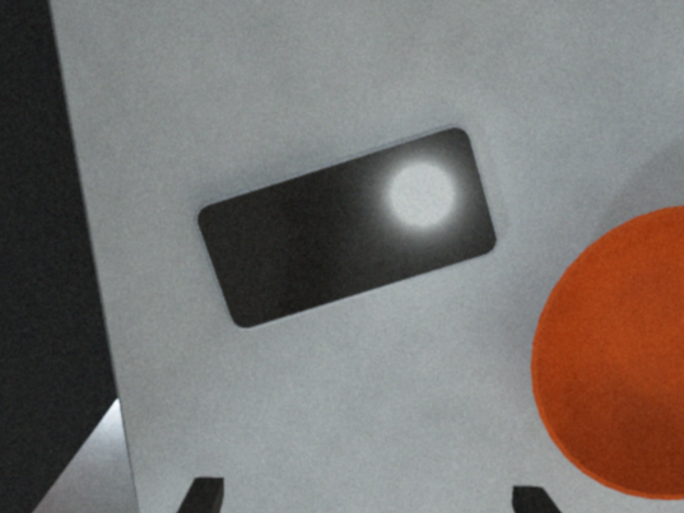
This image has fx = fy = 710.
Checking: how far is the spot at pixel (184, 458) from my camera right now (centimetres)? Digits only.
39.9
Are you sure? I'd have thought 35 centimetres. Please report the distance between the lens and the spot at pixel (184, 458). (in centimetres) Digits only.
39.9
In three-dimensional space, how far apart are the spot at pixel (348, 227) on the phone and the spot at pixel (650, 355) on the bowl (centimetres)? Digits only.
18.2
